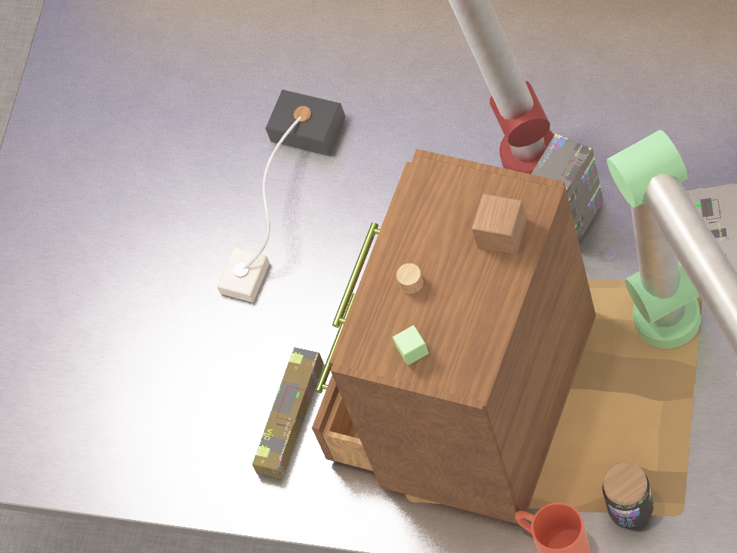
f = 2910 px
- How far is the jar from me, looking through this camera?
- 4.14 metres
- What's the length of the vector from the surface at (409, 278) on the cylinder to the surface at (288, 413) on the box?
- 0.47 metres
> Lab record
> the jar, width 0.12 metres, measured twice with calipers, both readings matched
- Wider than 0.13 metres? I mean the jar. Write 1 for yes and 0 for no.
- 0
